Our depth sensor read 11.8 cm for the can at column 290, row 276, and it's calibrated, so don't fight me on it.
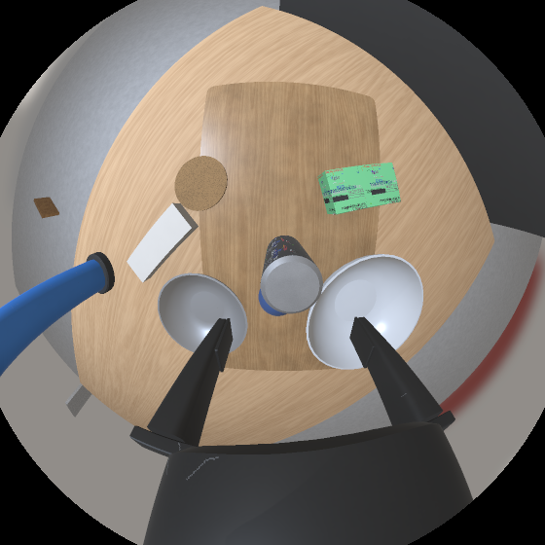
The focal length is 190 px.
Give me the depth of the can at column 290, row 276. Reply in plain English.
The range from the camera to the can at column 290, row 276 is 11.8 cm.
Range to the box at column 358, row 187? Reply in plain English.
Along the camera's viewing axis, the box at column 358, row 187 is 16.2 cm out.
